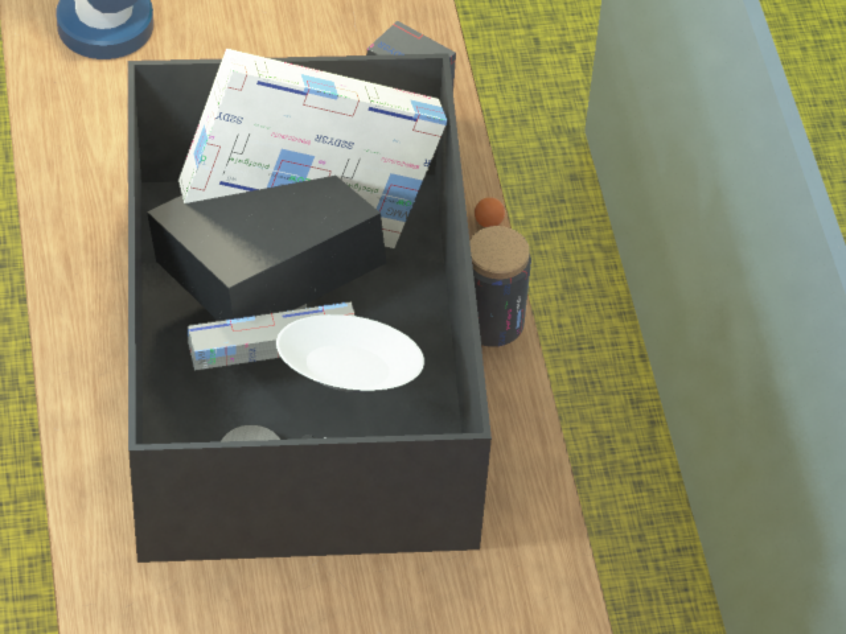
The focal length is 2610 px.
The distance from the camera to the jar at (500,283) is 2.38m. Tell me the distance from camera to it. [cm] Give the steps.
Depth = 238.0 cm (as stated)
So the depth is 238.0 cm.
